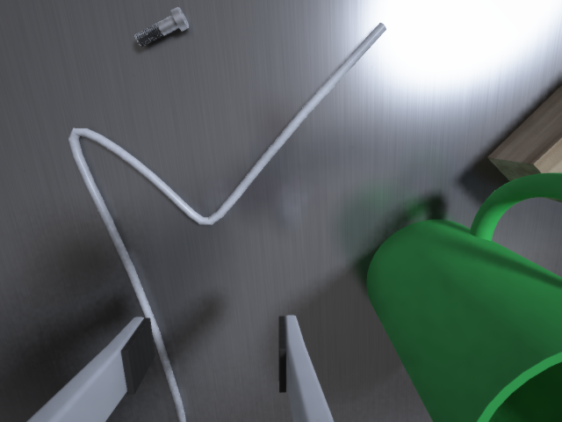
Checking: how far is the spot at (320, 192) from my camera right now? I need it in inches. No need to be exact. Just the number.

7

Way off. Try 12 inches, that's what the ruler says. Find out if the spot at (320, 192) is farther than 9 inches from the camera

Yep.

